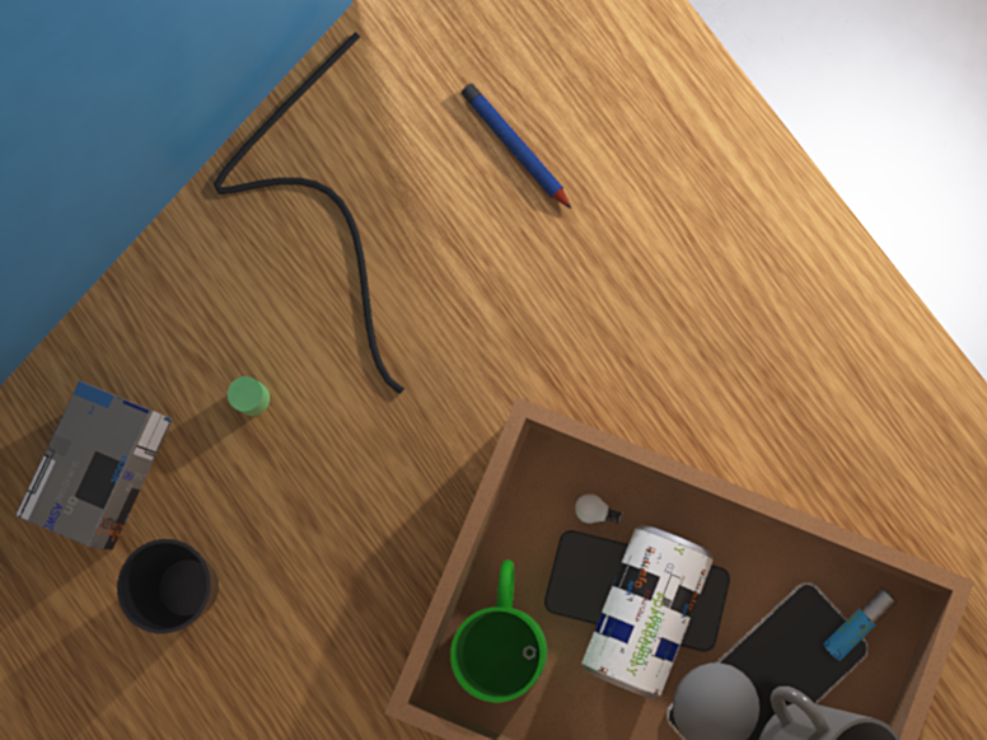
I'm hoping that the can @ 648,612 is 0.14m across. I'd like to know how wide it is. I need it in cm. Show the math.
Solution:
Depth: about 132.7 cm
Opposite edges: (609, 596), (686, 626)
Span in pixels = sqrt((686 - 609)^2 + (626 - 596)^2) = 83 px
Focal length: about 1710 px
Actual span = depth * span in pixels / focal length = 132.7 * 83 / 1710 = 6.4 cm
